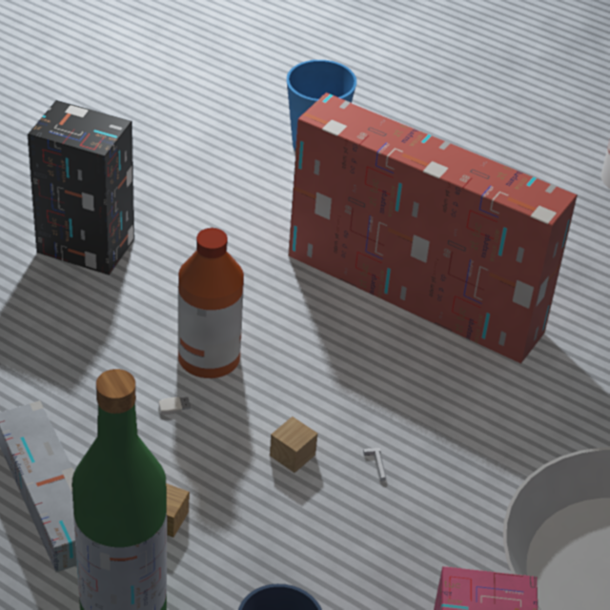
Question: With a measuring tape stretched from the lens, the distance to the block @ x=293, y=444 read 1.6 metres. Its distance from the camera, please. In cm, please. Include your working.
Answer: Depth = 160.0 cm (your figure)
No estimate is needed, so the answer is 160.0 cm.
